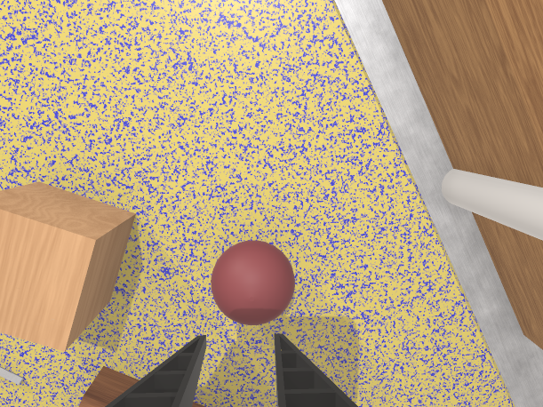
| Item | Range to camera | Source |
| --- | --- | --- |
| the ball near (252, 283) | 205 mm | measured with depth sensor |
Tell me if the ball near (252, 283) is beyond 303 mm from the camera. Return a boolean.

false

